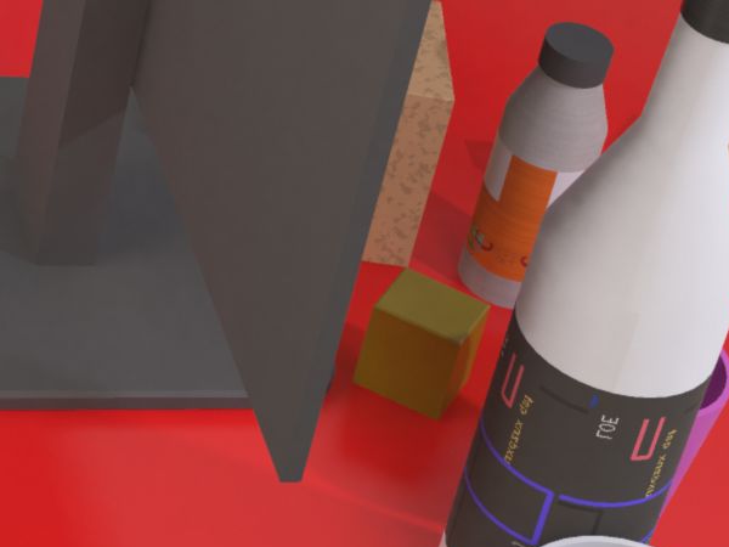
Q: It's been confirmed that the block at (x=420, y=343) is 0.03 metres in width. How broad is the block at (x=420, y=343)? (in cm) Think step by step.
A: Real size ≈ 3.0 cm (your figure)
No estimate is needed, so the answer is 3.0 cm.
